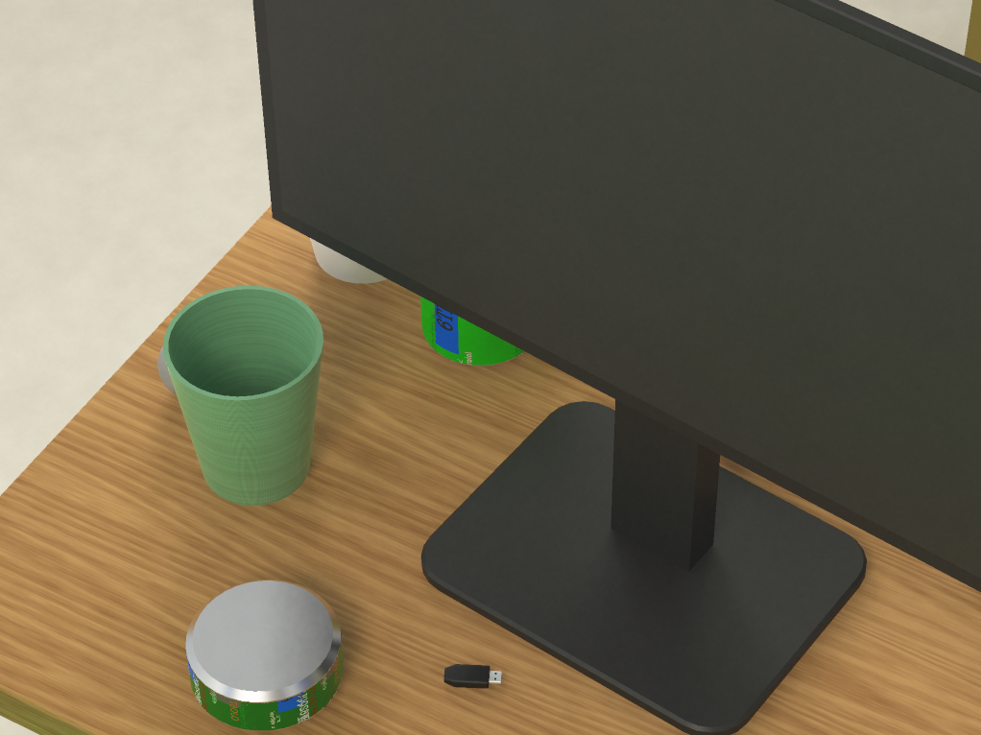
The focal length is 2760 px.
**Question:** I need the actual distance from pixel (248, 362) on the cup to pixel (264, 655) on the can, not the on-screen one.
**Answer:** About 0.21 meters, straight-line.

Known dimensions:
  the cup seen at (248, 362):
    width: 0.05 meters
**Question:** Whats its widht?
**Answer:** 0.05 meters, as you mentioned.

